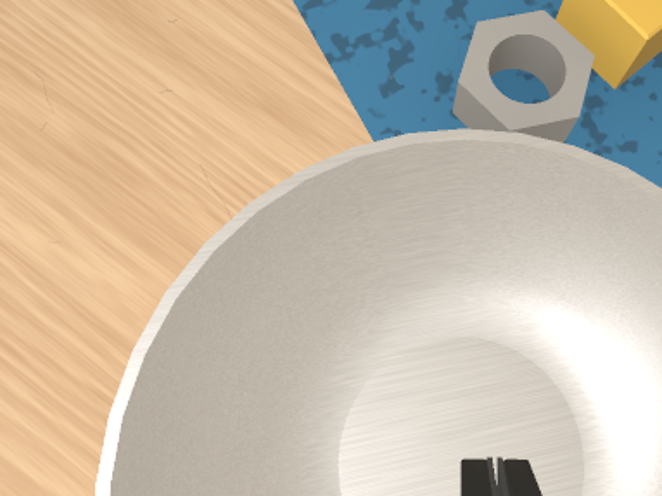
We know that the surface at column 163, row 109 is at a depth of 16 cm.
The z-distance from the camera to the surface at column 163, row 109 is 16 cm.
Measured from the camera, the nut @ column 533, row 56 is 14.7 cm away.
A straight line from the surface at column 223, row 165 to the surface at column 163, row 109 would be 2.1 cm long.
